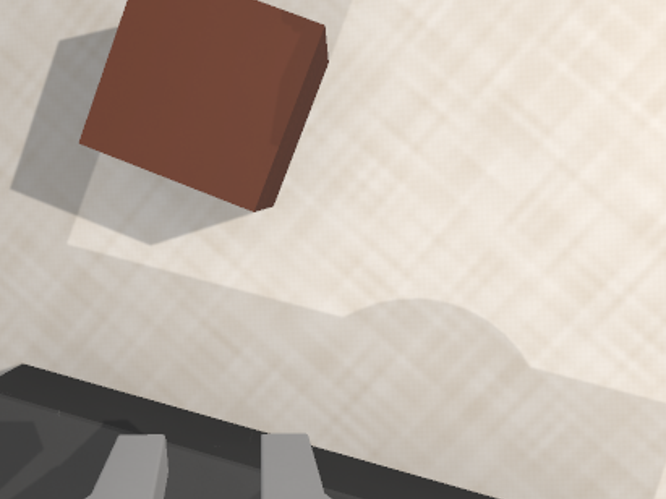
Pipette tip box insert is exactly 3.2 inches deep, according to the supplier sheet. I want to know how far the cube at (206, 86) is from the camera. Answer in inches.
The camera is 6.6 inches from the cube at (206, 86).
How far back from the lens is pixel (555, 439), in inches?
About 9 inches from the camera.
